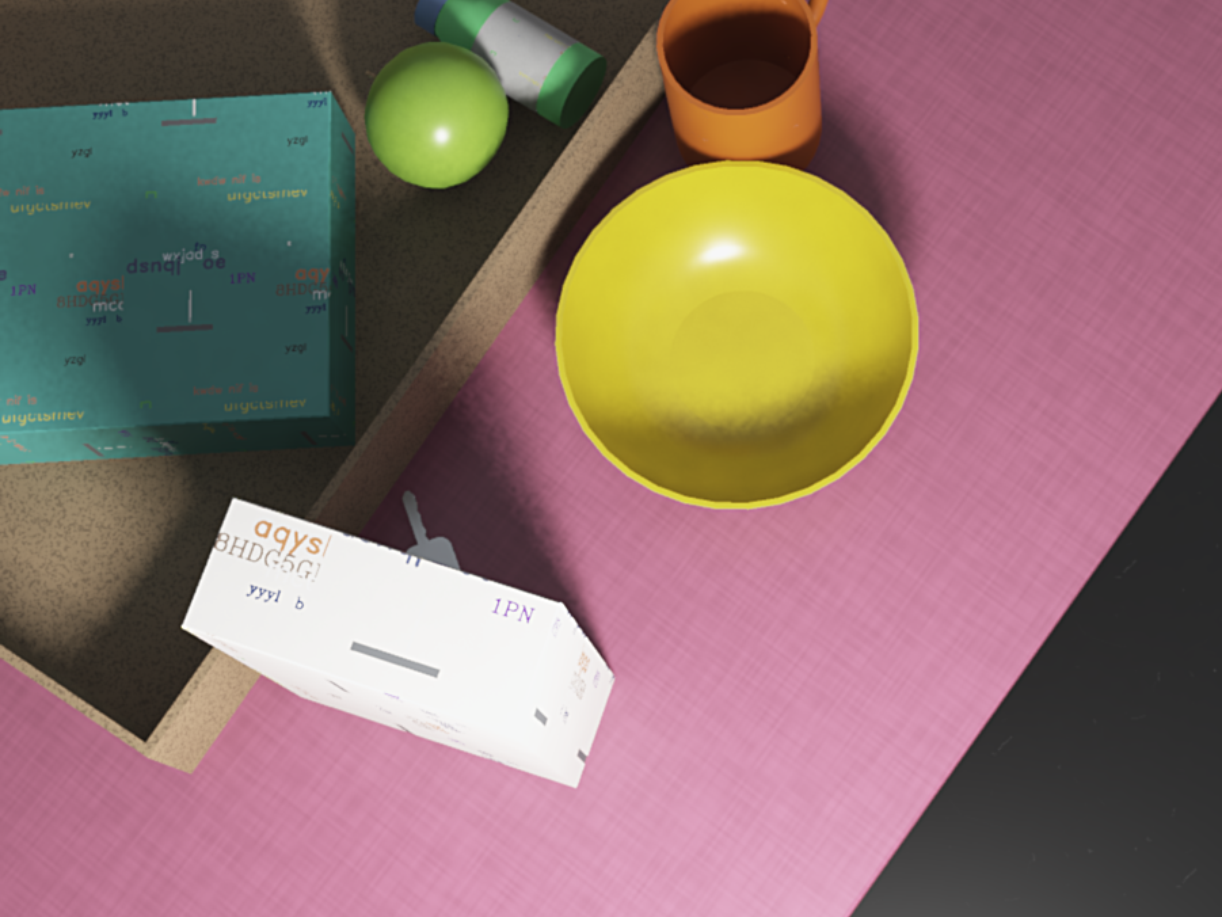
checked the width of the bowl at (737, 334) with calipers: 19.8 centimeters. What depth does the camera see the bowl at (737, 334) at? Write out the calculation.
Actual size ≈ 19.8 cm (from the question)
Edges: (556, 335), (917, 335)
Size in pixels = 917 - 556 = 361 px
Focal length ≈ 2360 px
Depth = focal length · actual size / size in pixels = 2360 · 19.8 / 361 = 129.4 cm
